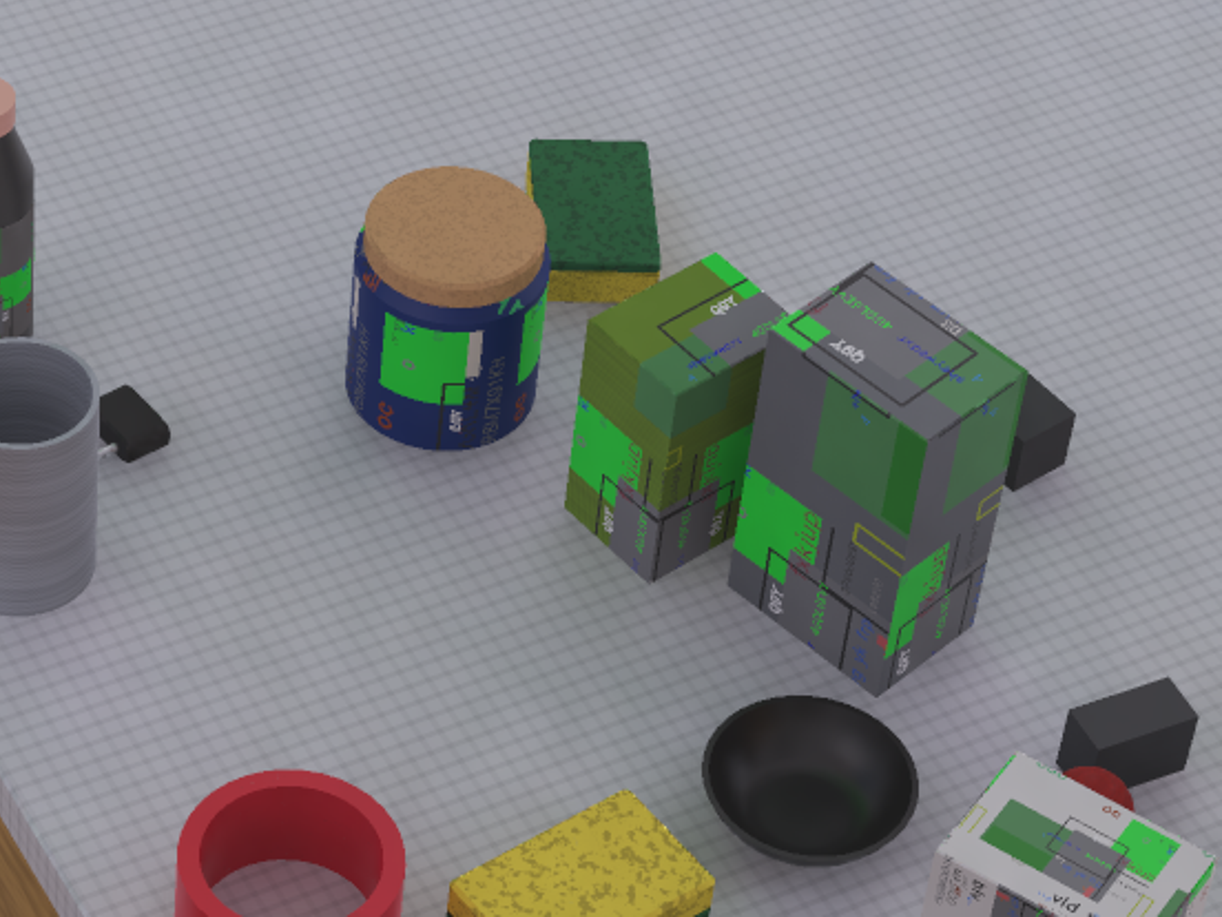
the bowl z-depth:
2.03 m
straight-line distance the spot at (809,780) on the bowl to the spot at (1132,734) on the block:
0.14 m
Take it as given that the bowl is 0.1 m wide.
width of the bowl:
0.1 m
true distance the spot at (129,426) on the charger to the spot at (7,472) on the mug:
0.15 m
